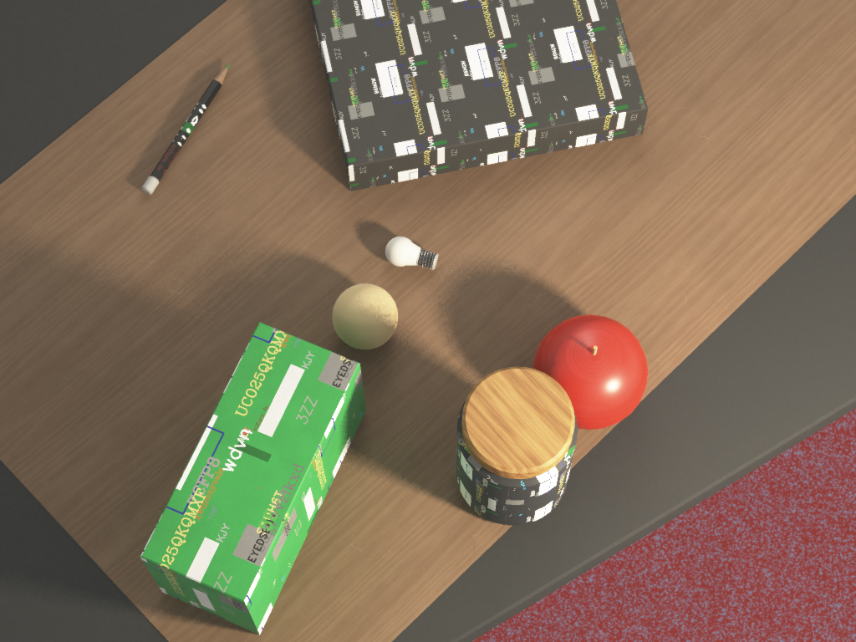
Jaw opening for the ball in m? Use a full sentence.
The physical width of the ball comes out to 0.041 metres.
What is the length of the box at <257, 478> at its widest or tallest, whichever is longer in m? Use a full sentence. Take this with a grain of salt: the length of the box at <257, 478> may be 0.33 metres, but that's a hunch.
Along its longest axis, the box at <257, 478> measures 0.176 metres.
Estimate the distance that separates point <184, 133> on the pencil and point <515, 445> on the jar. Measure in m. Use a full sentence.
Taking depth into account, point <184, 133> on the pencil and point <515, 445> on the jar are 0.354 metres apart.
